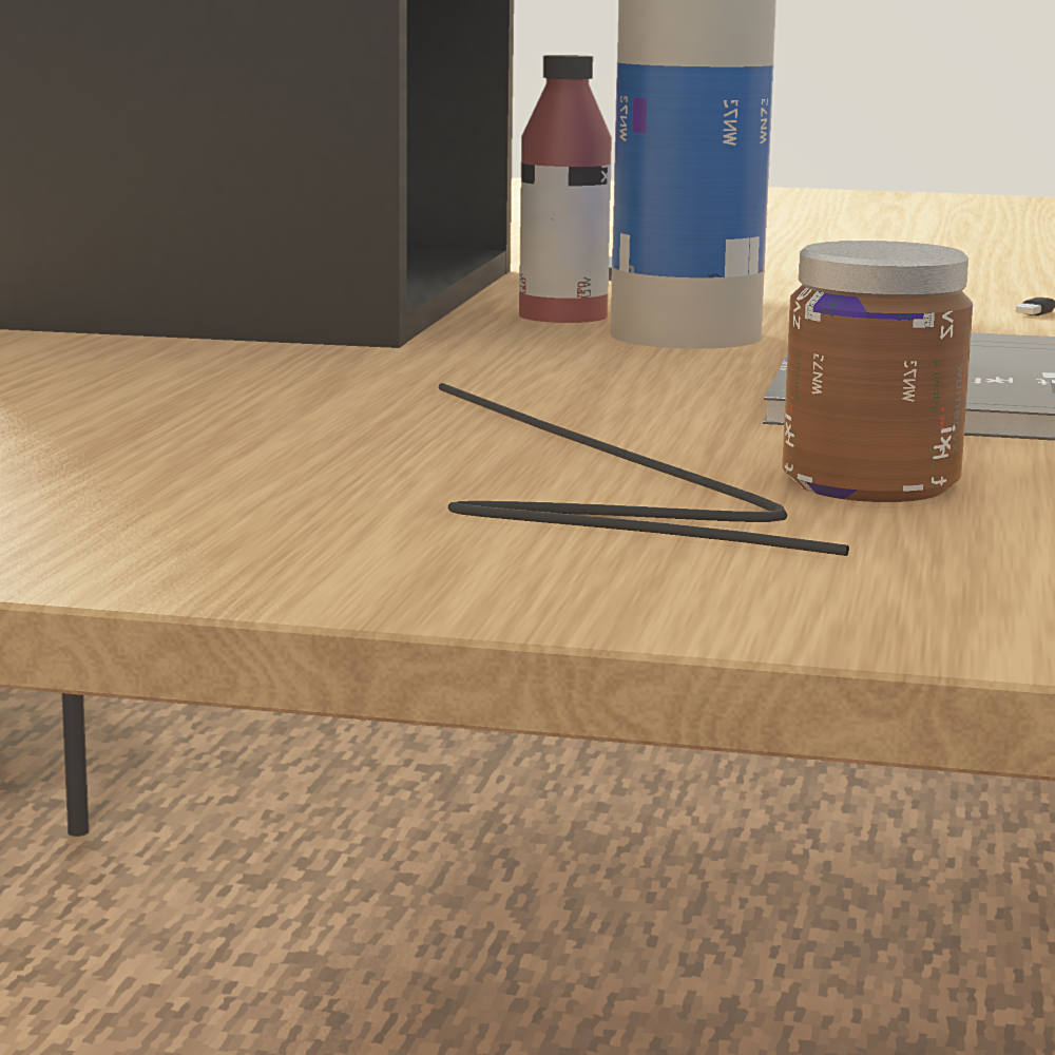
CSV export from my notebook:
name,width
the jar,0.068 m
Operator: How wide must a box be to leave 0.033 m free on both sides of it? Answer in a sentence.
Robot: It works out to 0.134 m.
